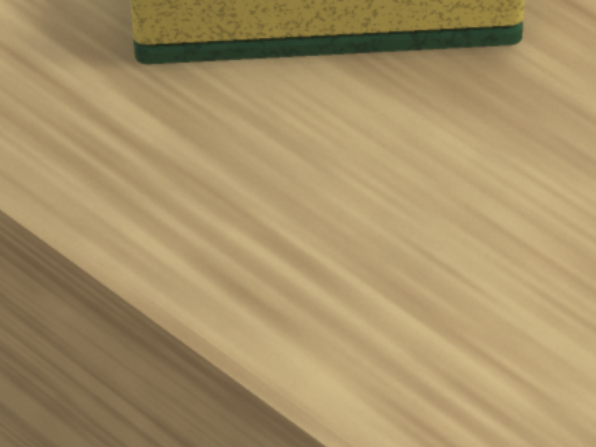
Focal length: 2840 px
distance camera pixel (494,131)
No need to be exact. 0.69 meters.
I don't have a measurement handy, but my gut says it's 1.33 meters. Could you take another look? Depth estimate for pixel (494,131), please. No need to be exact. 0.69 meters.
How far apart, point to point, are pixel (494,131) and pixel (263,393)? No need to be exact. 0.1 meters.
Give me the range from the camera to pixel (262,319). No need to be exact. 0.65 meters.
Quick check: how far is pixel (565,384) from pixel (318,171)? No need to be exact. 0.09 meters.
